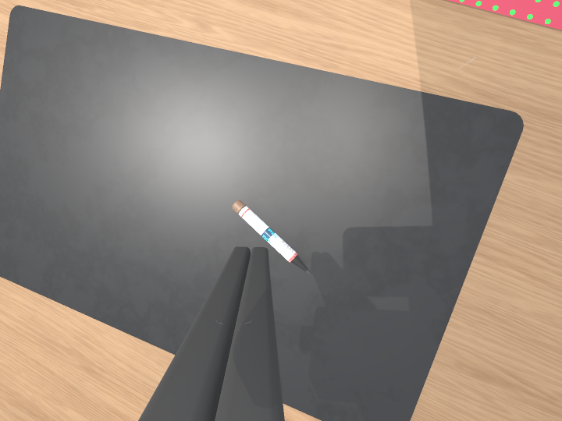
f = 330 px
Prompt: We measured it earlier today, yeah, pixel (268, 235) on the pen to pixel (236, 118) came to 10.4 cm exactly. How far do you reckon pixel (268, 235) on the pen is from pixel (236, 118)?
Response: 10.4 cm.

